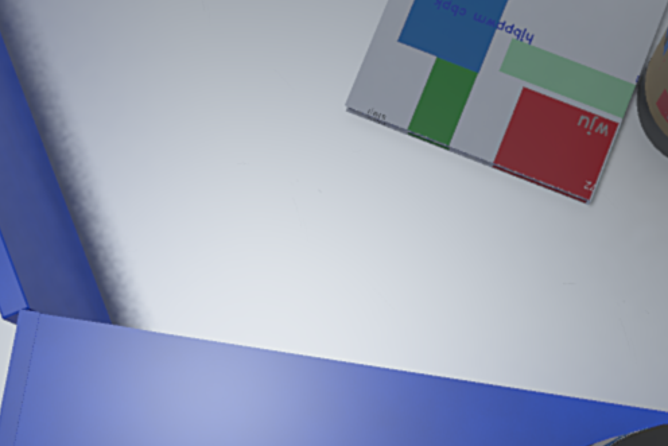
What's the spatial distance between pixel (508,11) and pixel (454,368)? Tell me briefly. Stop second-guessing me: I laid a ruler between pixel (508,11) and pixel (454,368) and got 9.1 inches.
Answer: The 3D distance between pixel (508,11) and pixel (454,368) comes to 9.1 inches.
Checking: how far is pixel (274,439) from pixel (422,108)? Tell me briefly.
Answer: The 3D distance between pixel (274,439) and pixel (422,108) comes to 12.7 inches.
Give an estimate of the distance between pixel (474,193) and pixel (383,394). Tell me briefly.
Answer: Going straight from pixel (474,193) to pixel (383,394) covers 11.4 inches.
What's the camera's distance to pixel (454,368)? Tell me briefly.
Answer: Along the camera's viewing axis, pixel (454,368) is 38.8 inches out.
